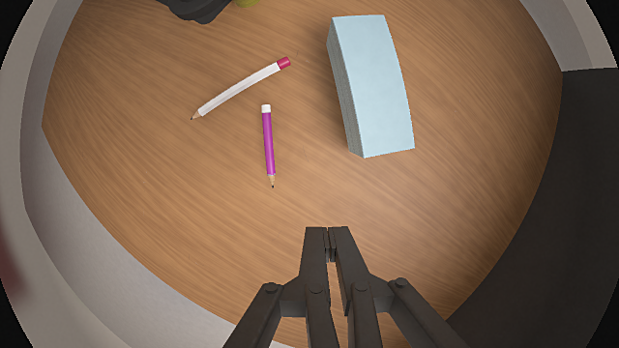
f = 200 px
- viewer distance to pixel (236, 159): 8.3 inches
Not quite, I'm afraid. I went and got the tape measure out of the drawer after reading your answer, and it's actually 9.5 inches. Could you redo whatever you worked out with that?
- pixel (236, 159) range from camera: 9.5 inches
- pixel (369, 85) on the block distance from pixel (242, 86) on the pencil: 5.6 inches
